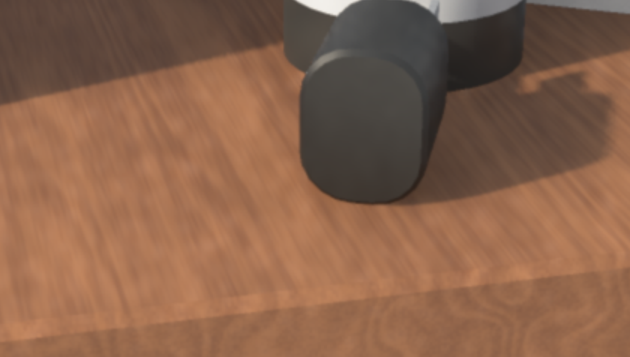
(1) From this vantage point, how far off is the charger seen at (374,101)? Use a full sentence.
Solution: Relative to the camera, the charger seen at (374,101) sits at a depth of 285 mm.
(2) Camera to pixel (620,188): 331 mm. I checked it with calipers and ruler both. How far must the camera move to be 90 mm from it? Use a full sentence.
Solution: It works out to 241 mm.
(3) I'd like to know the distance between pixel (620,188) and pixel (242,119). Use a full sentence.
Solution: In the real scene, pixel (620,188) and pixel (242,119) are separated by 82 mm, point to point.
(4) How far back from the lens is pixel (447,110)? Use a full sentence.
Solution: Measured from the camera, pixel (447,110) is 366 mm away.
